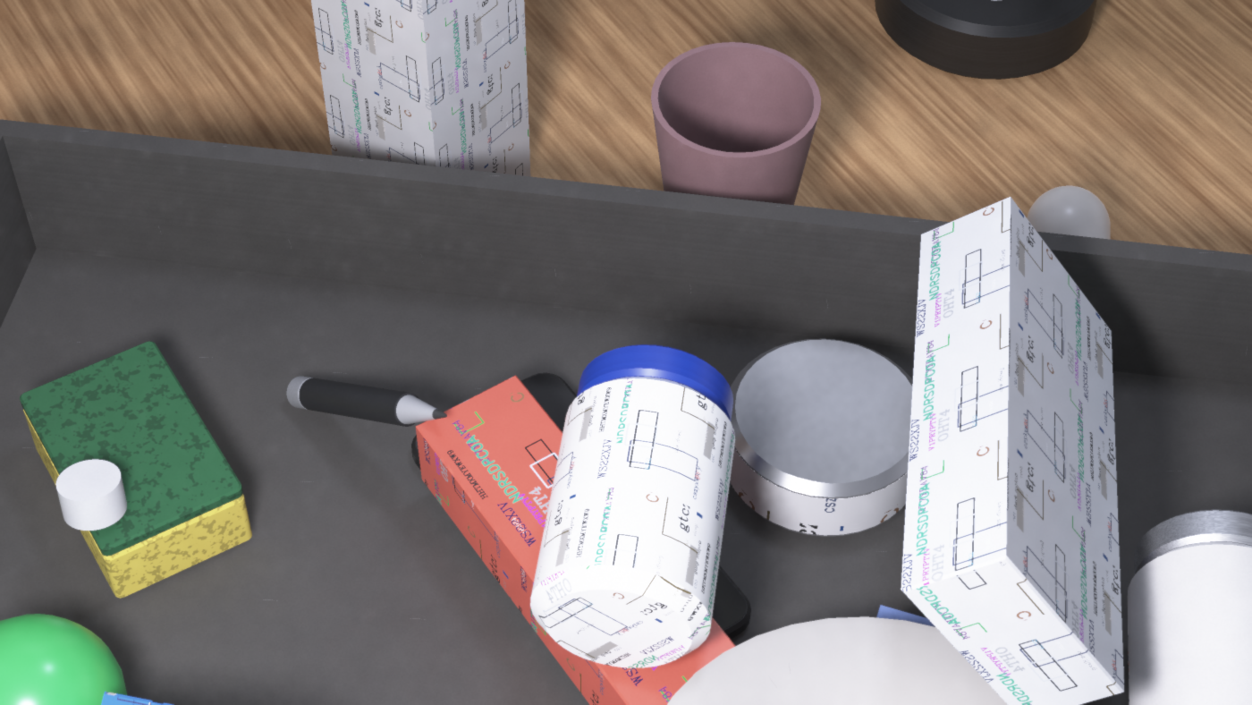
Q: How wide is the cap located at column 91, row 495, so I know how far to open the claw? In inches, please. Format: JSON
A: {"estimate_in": 0.9}
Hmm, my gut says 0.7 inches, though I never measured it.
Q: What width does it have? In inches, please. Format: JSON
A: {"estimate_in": 0.9}
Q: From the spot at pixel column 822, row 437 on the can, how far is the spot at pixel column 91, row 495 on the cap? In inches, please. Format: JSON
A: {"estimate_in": 11.5}
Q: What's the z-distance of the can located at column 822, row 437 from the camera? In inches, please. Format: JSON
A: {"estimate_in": 33.6}
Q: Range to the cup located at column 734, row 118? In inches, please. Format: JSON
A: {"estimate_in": 37.7}
